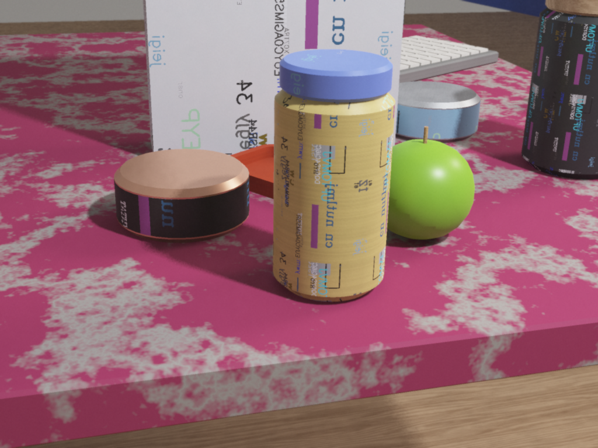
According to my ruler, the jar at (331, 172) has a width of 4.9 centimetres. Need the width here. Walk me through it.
True size = 4.9 cm, as given
There's nothing to calculate: the width is 4.9 cm.
